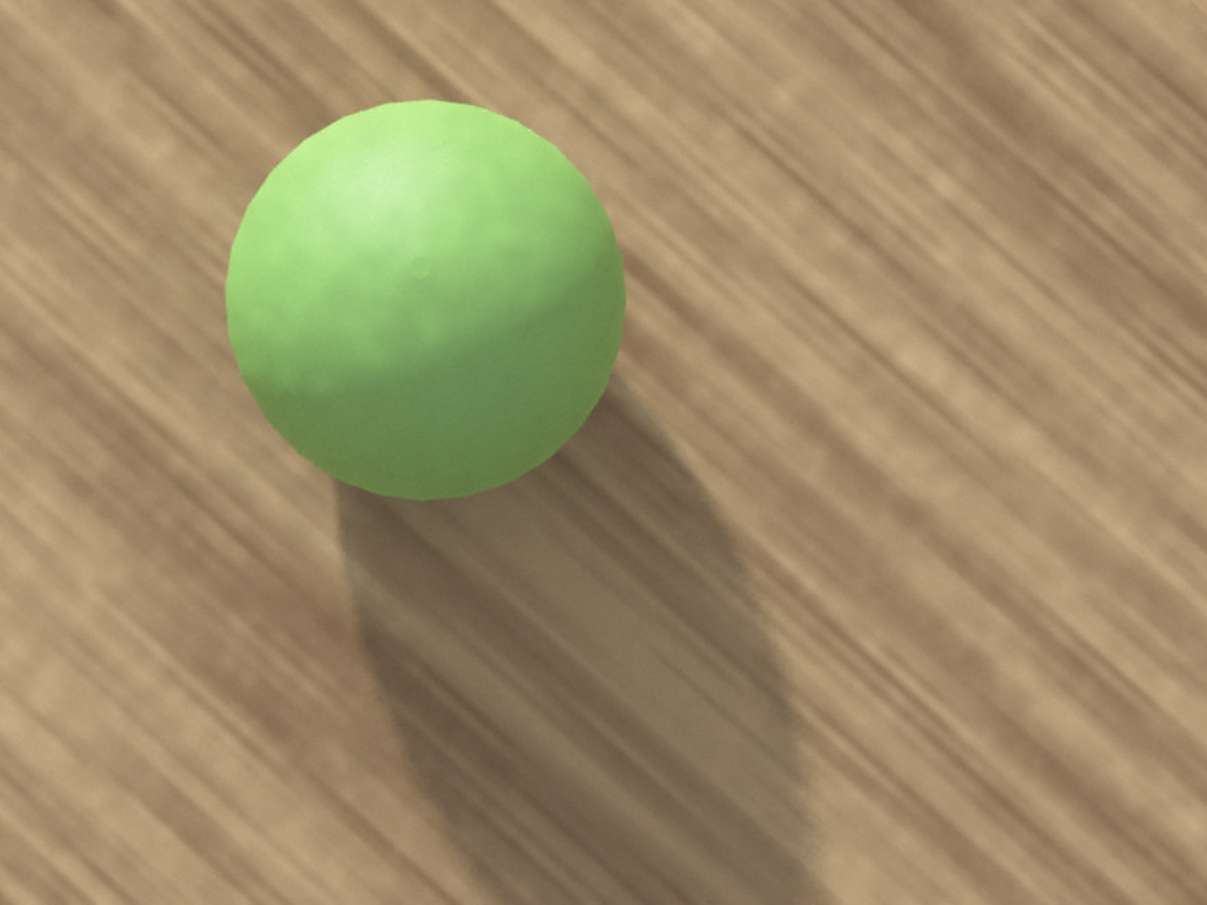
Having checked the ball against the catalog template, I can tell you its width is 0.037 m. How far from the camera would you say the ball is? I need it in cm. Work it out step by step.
True size = 3.7 cm (from the question)
Opposite edges: (237, 363), (614, 237)
Size in the image = √((614 - 237)² + (363 - 237)²) = 397 px
Focal length ≈ 3340 px
Depth = focal length × true size / size in the image = 3340 × 3.7 / 397 = 31.1 cm
